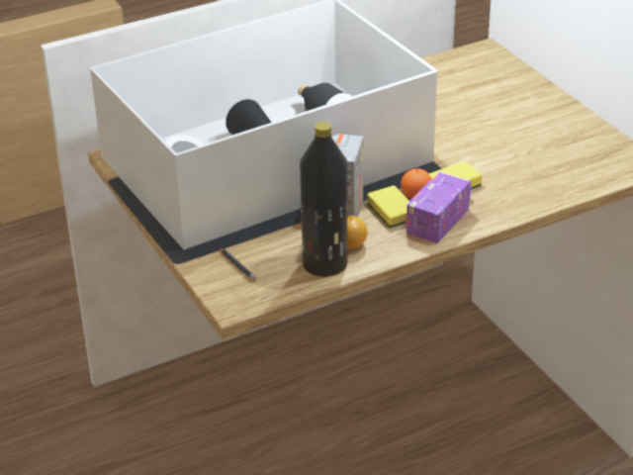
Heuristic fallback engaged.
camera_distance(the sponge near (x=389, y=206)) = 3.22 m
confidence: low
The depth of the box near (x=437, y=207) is 2.69 m.
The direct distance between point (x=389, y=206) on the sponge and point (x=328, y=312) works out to 1.14 m.
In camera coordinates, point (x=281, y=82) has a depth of 3.14 m.
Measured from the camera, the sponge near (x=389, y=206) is 2.77 m away.
